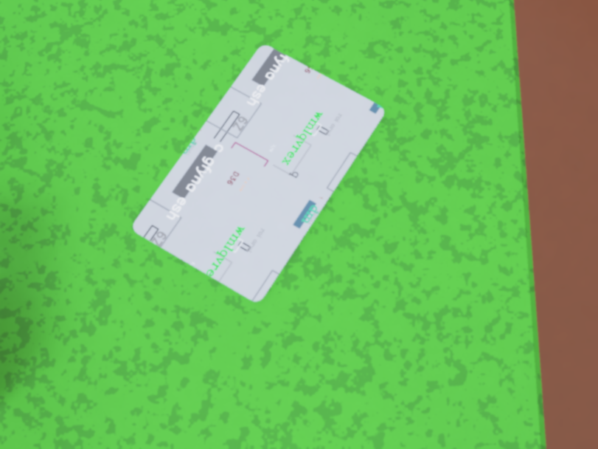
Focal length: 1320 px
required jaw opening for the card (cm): 5.4
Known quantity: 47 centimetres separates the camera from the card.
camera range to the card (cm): 47
